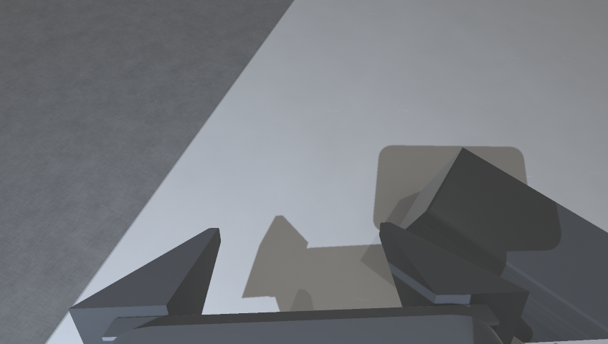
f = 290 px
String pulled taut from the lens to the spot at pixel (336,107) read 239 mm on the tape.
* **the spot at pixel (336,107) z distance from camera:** 239 mm.
